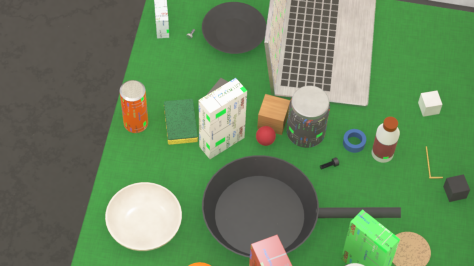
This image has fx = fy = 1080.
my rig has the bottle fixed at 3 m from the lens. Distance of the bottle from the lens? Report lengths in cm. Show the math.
Distance: about 300.0 cm (your figure)
Answer: 300.0 cm
